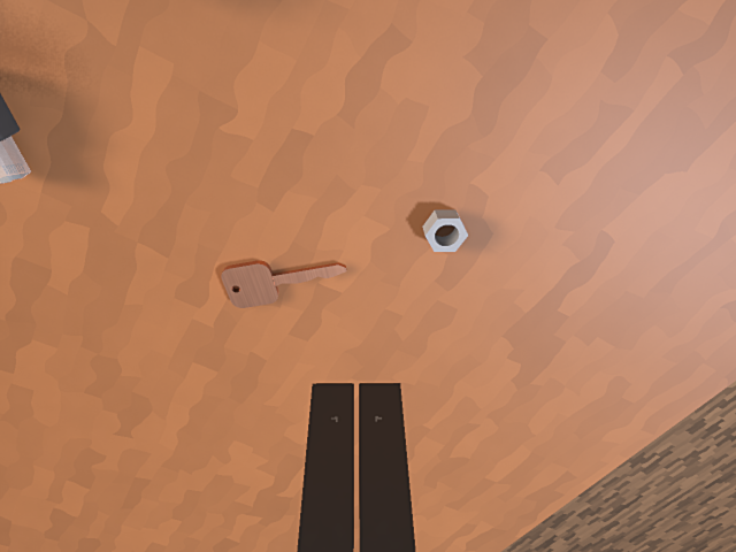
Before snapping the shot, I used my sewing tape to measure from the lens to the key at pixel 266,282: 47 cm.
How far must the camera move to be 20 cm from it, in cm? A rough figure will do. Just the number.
27
